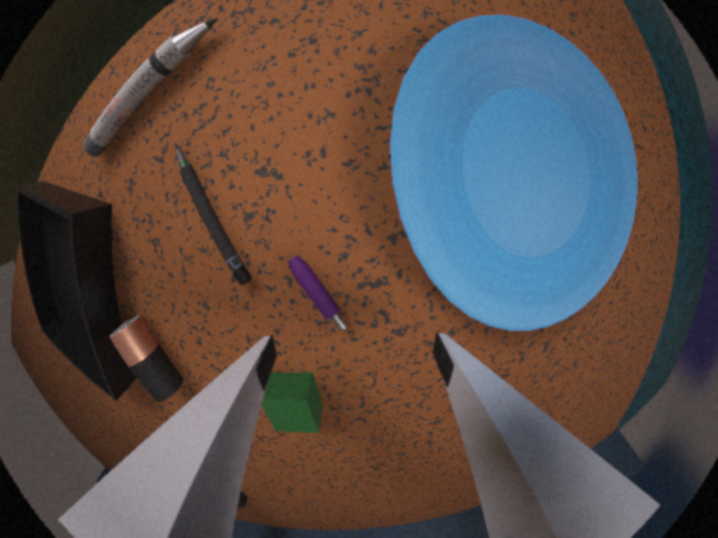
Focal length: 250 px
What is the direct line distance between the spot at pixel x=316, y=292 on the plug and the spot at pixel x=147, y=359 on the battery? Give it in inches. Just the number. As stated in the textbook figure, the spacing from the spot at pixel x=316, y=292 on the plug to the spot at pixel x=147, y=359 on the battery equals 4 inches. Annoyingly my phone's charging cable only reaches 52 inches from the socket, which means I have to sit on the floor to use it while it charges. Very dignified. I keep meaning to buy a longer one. 4
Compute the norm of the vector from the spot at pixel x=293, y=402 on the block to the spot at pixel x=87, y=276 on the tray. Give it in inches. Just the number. 4.9
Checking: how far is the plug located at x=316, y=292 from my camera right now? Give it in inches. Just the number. 3.5
